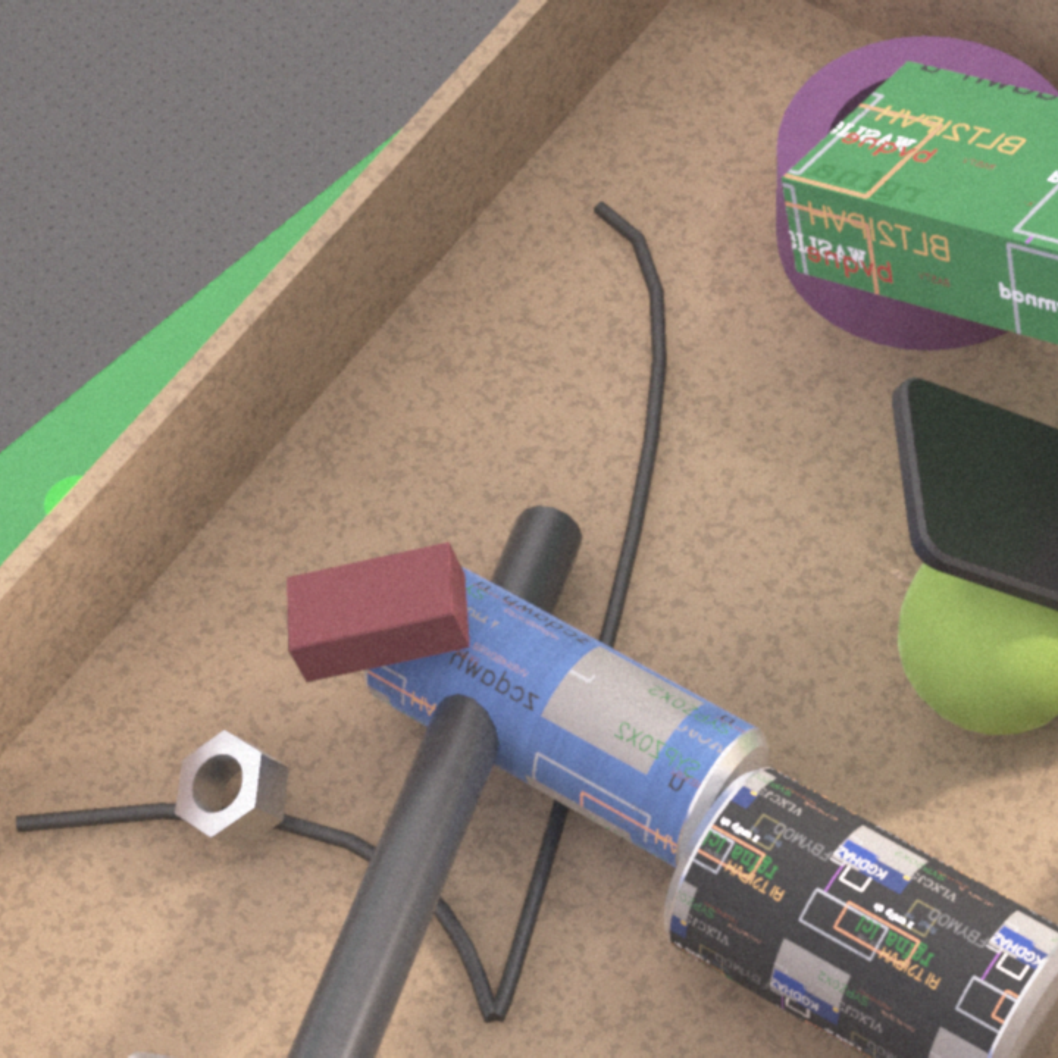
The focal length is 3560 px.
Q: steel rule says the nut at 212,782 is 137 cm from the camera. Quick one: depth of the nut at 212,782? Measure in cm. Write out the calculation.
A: Distance = 137.0 cm (your figure)
No estimate is needed, so the answer is 137.0 cm.
